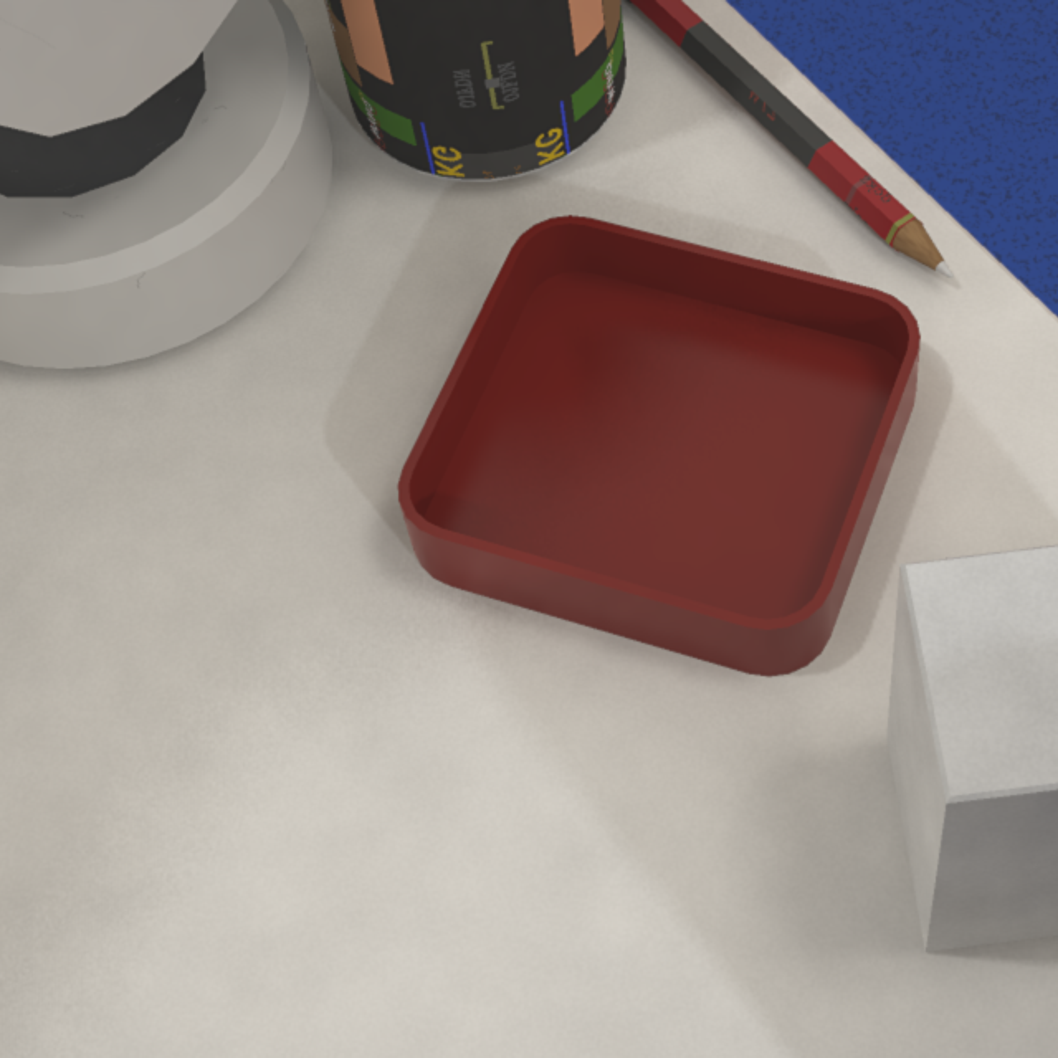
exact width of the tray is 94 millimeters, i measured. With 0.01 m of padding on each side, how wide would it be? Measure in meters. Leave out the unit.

0.114

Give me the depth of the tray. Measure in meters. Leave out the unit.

0.463

